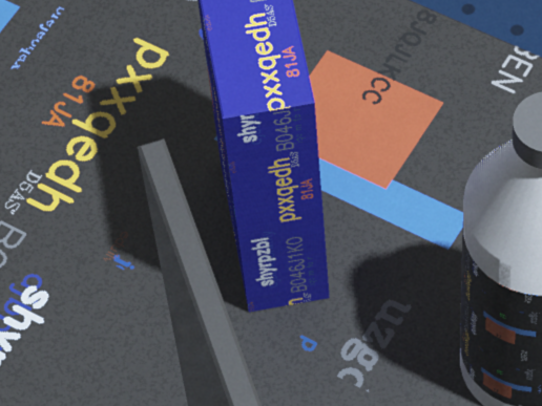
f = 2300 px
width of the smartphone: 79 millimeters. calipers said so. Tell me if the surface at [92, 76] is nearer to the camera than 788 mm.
no
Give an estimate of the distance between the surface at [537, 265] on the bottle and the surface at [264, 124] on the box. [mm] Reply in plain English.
The direct distance between the surface at [537, 265] on the bottle and the surface at [264, 124] on the box works out to 133 mm.
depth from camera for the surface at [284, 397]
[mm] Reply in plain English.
In camera coordinates, the surface at [284, 397] has a depth of 1106 mm.
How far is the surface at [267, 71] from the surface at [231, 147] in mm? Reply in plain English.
The direct distance between the surface at [267, 71] and the surface at [231, 147] works out to 37 mm.
